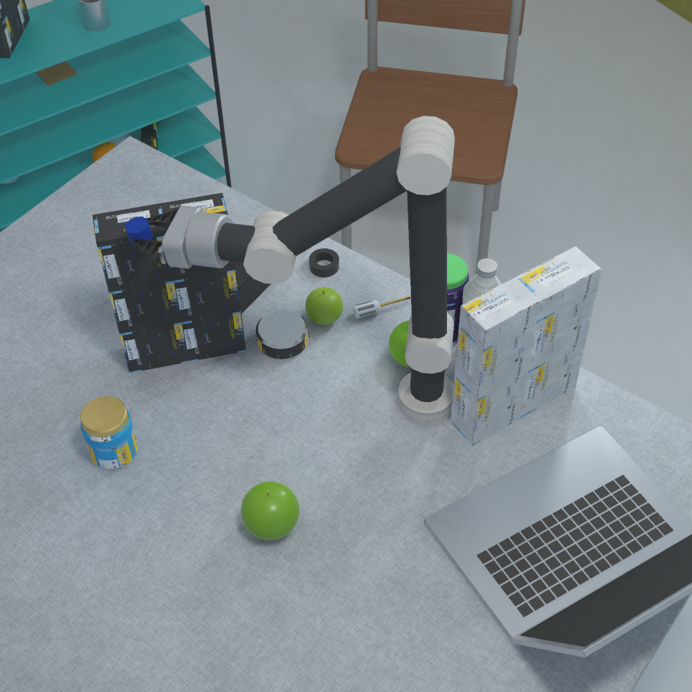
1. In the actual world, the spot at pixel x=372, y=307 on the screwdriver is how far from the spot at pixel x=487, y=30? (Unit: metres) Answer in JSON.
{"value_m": 1.39}
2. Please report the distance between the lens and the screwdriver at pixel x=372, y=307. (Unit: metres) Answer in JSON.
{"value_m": 1.89}
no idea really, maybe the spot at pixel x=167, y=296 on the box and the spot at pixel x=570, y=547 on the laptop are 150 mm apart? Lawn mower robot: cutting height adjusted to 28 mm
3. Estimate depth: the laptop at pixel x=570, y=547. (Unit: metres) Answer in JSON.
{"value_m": 1.59}
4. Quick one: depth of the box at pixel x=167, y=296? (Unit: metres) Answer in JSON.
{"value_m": 1.72}
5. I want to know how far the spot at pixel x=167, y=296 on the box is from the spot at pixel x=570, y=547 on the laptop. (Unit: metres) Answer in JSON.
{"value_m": 0.7}
